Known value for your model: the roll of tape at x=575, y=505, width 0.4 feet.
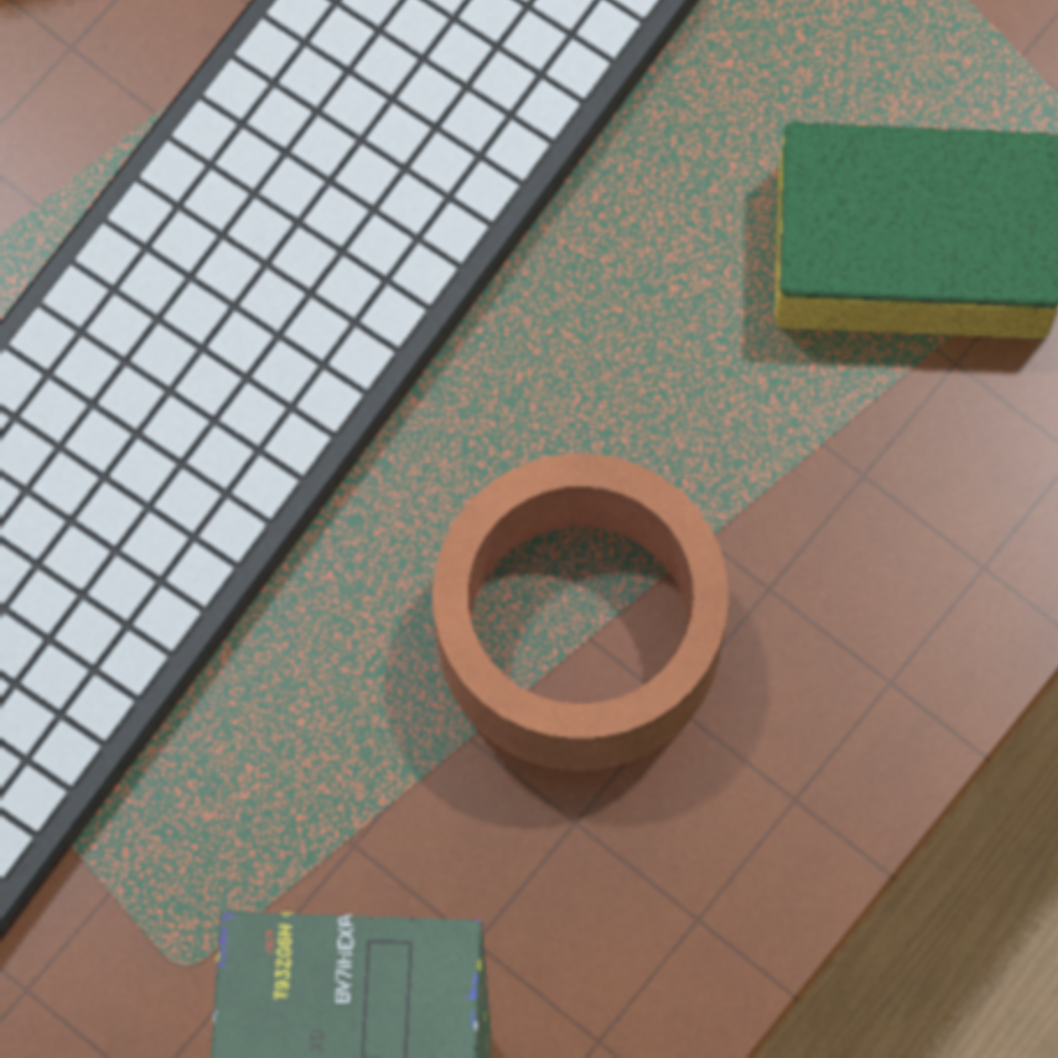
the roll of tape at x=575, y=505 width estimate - 0.4 feet
